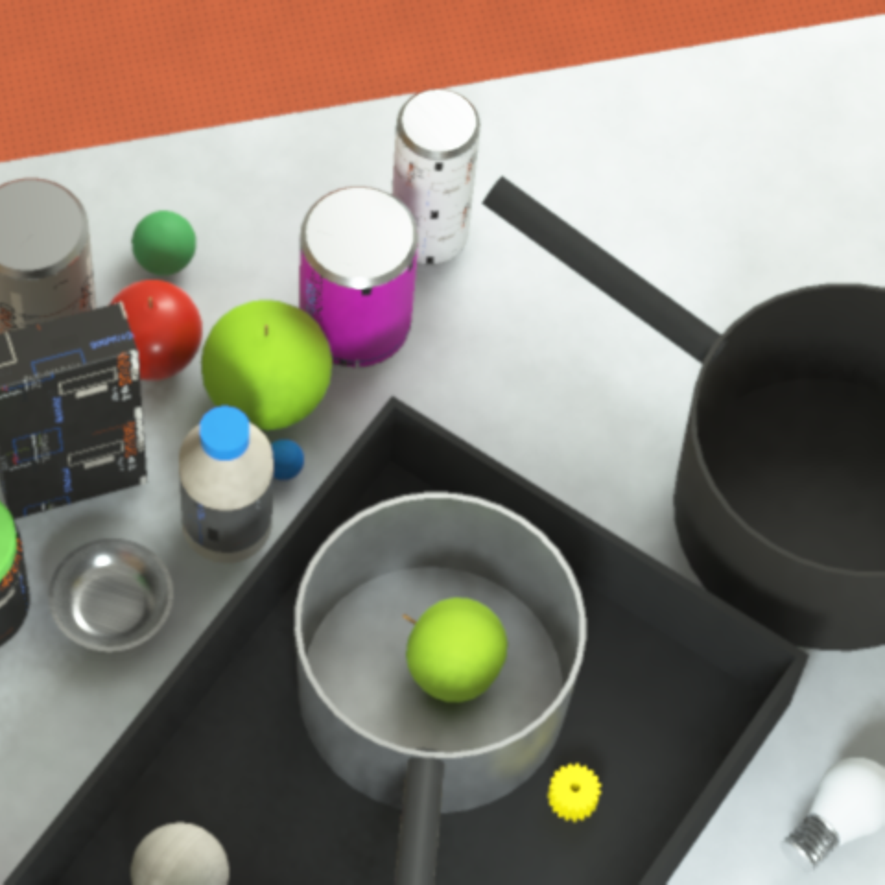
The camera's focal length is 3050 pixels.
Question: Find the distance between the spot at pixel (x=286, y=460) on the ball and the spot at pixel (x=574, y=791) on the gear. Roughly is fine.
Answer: Close to 0.3 m.

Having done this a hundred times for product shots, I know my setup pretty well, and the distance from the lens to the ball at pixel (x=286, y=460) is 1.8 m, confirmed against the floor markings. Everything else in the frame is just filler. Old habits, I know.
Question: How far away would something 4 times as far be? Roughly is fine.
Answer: That would be 7.2 m.

